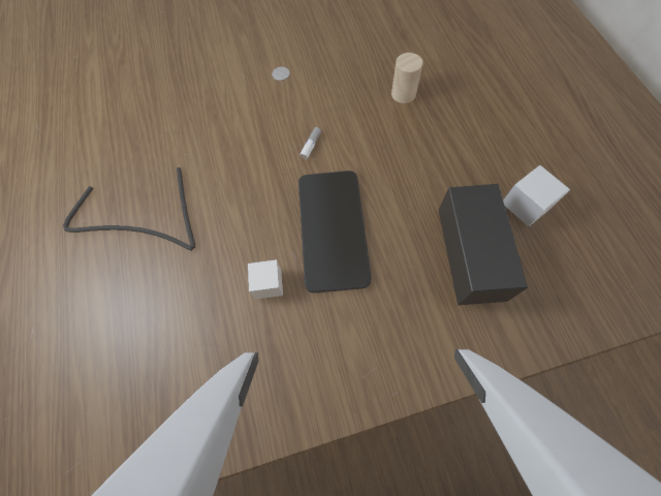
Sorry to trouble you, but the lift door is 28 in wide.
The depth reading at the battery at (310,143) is 18.3 in.
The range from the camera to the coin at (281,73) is 20.6 in.
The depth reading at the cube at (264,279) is 14.9 in.
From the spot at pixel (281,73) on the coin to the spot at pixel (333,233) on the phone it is 10.2 in.
